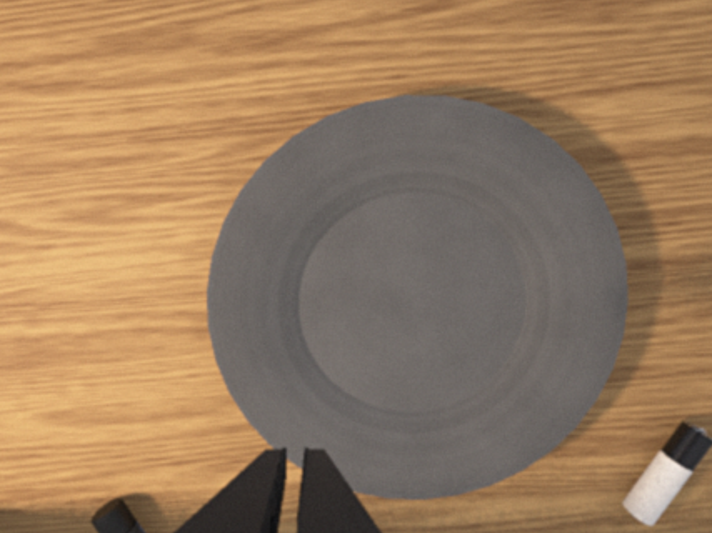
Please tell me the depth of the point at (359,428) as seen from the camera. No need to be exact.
0.23 meters
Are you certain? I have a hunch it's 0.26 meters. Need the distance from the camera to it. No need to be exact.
0.23 meters
